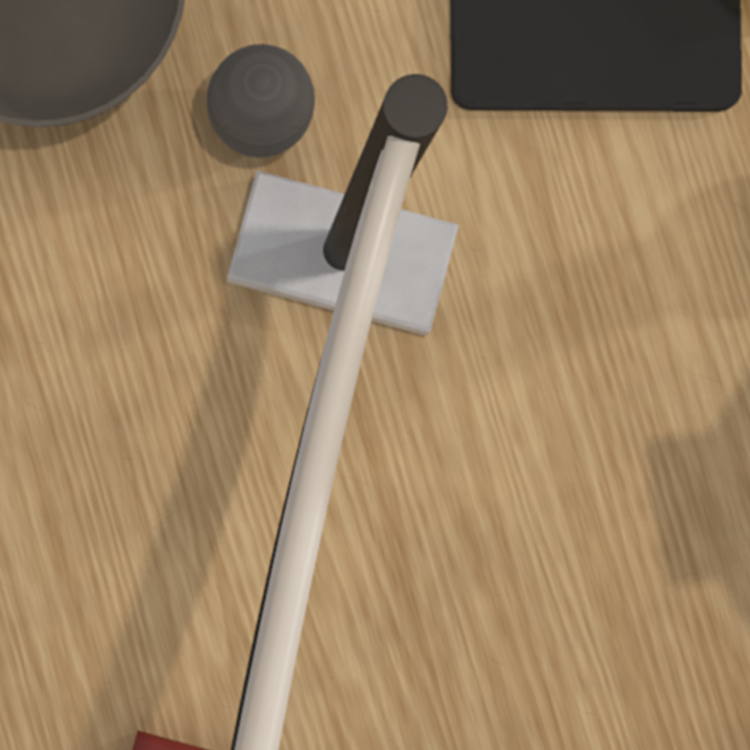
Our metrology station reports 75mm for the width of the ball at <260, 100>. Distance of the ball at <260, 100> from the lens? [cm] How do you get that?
Physical size = 7.5 cm (given)
Opposite edges: (207, 100), (314, 100)
Size in the image = 314 - 207 = 107 px
Focal length ≈ 1140 px
Distance = focal length * physical size / size in the image = 1140 * 7.5 / 107 = 79.9 cm
